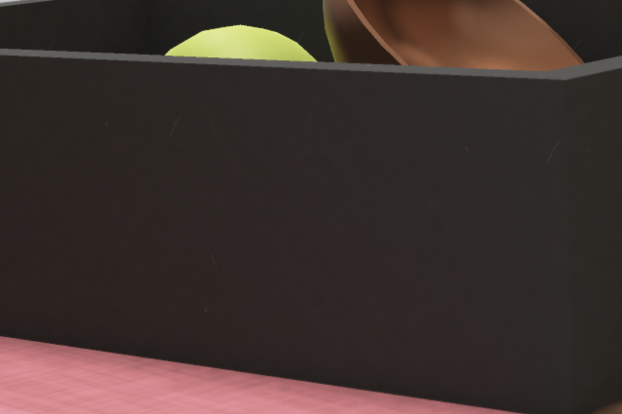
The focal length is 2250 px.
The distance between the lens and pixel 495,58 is 68 centimetres.
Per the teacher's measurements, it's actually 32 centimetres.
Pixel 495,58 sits 32 centimetres from the camera.
